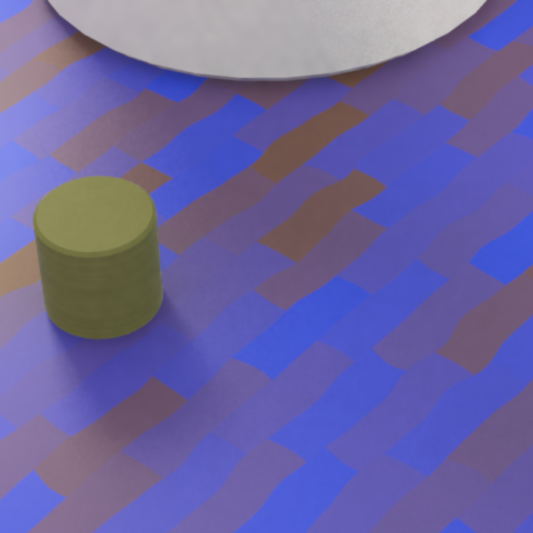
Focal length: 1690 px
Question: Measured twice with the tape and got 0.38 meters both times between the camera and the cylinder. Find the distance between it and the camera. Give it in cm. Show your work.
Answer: Distance ≈ 38.0 cm (given)
So the depth is 38.0 cm.
